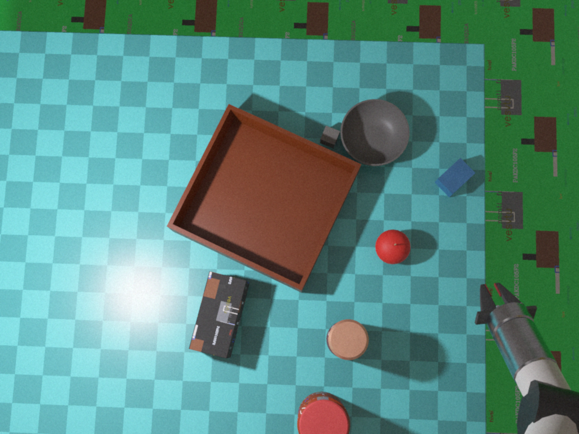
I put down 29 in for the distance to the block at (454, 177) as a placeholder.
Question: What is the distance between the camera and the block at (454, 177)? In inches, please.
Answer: The block at (454, 177) sits about 53 in away.

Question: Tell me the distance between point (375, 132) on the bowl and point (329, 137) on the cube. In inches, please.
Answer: Roughly 4 in in a straight line.

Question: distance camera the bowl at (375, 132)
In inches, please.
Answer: 55 in from the camera.

